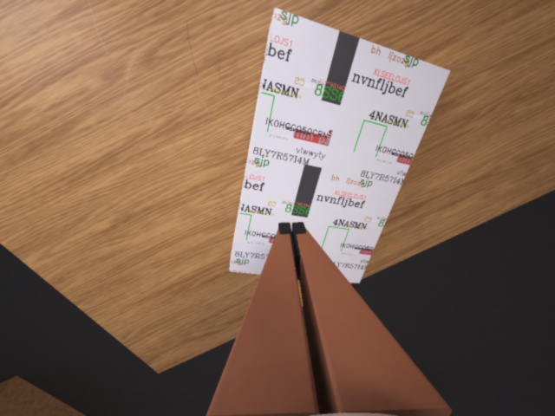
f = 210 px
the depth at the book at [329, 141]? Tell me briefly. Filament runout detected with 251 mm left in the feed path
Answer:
Approximately 197 mm.
